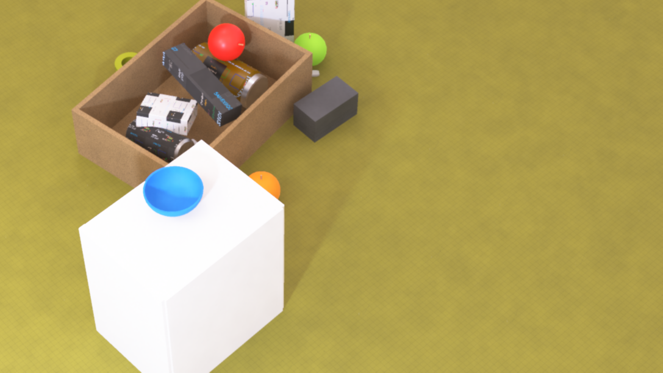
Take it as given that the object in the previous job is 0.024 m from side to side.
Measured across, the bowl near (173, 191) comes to 0.09 m.
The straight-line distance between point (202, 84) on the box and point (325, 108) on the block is 0.24 m.
